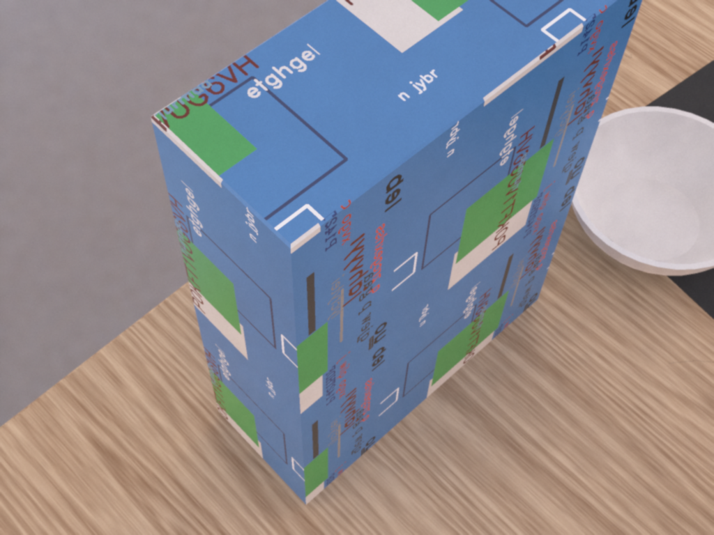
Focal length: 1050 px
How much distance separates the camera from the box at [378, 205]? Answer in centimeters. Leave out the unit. 29.9
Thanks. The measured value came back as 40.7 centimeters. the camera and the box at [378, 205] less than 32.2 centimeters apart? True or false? False.
